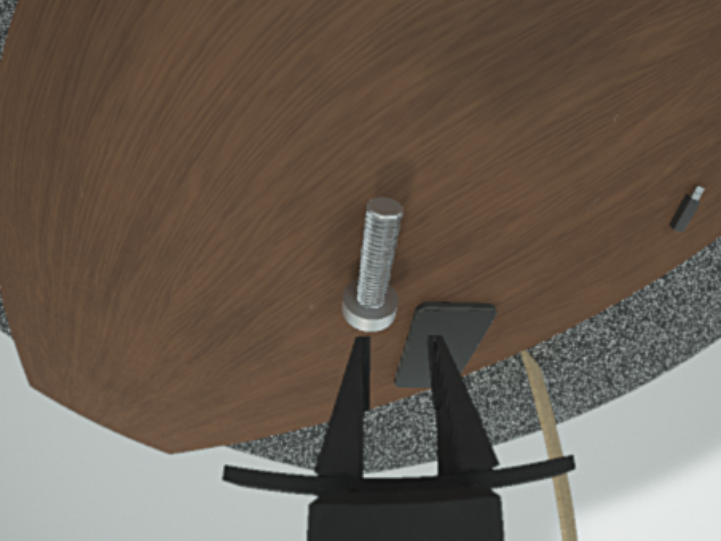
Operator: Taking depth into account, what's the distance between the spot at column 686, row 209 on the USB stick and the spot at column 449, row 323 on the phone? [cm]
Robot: approx. 23 cm
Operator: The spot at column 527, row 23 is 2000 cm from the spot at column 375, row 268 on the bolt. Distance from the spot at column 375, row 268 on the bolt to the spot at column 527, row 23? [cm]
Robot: 2000 cm can't be right. It looks like about 15.9 cm.
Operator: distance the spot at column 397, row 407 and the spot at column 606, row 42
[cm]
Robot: approx. 282.7 cm
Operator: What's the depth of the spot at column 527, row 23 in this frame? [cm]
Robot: approx. 11 cm
